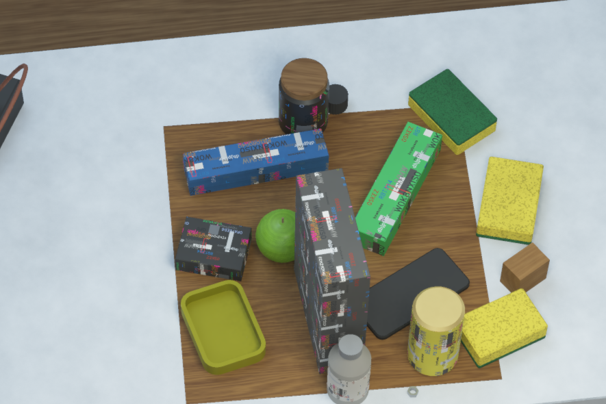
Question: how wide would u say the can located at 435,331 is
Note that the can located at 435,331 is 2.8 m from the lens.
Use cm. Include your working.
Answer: Depth: about 280.0 cm, as given
Edge pixels: (410, 328), (460, 334)
Apparent span = sqrt((460 - 410)^2 + (334 - 328)^2) = 50 px
Focal length: about 2200 px
Actual span = depth * apparent span / focal length = 280.0 * 50 / 2200 = 6.4 cm
